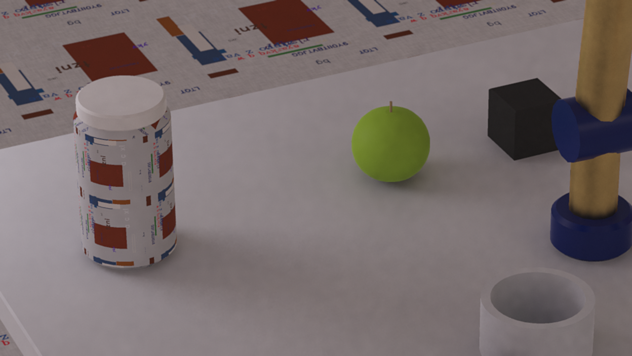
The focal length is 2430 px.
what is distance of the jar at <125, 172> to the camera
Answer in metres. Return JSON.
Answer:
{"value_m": 2.02}
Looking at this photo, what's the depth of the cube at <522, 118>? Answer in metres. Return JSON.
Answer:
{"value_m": 2.21}
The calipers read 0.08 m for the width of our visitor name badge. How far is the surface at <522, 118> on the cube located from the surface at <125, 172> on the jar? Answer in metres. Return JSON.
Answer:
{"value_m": 0.4}
